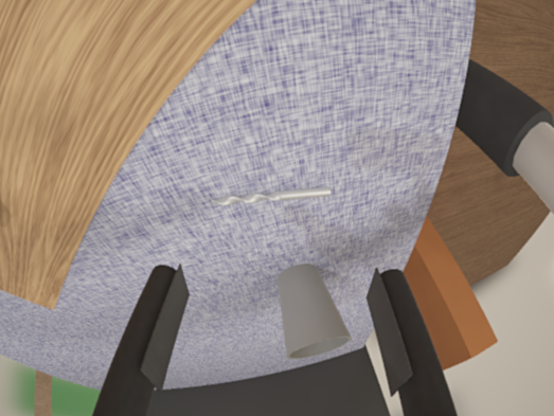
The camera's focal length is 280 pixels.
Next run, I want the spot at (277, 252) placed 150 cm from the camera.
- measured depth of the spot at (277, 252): 26 cm.
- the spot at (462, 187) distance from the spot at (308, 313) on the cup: 200.2 cm.
